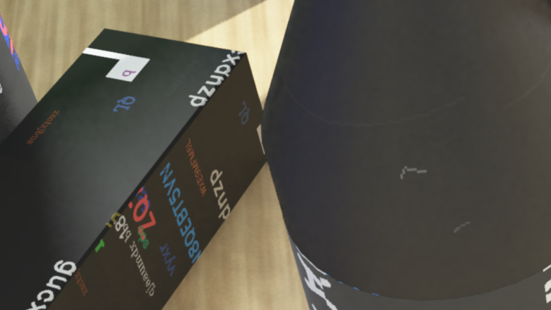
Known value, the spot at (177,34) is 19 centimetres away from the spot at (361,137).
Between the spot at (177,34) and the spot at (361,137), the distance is 19 centimetres.
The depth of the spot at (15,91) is 27.7 centimetres.
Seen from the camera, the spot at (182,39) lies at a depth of 33 centimetres.
